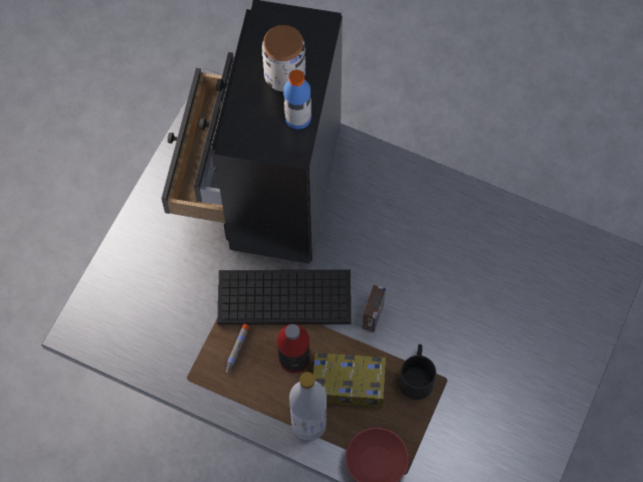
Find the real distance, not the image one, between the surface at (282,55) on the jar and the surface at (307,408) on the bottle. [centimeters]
71 centimetres.
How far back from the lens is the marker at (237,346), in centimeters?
298 centimetres.
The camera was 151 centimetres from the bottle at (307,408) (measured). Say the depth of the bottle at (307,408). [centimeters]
151 centimetres.
